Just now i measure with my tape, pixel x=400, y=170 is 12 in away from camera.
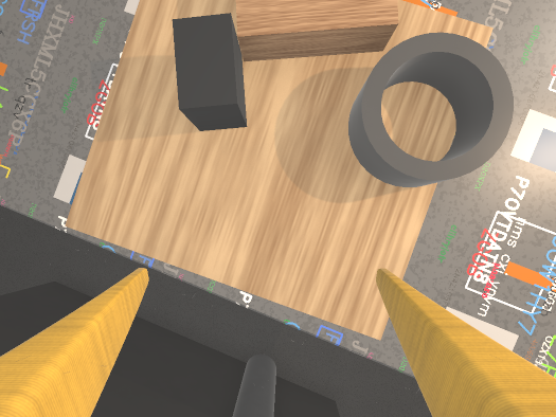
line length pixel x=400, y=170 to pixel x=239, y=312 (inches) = 41
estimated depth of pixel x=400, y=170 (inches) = 12
